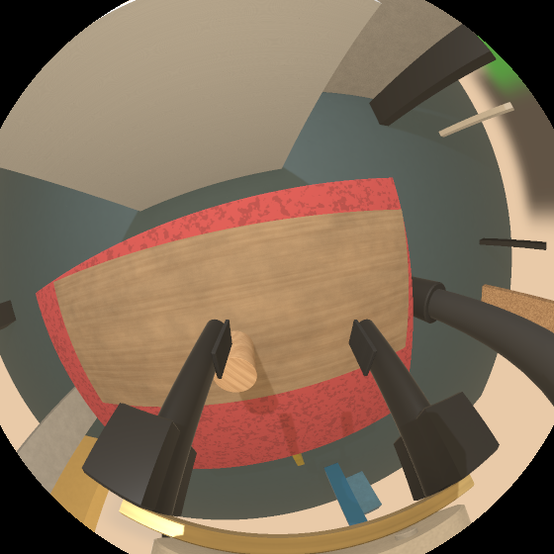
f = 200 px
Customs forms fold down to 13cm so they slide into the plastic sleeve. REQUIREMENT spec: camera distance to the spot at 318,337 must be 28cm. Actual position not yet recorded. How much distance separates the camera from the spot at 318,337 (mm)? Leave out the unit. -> 293
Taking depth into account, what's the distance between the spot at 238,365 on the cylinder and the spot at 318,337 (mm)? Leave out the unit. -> 142
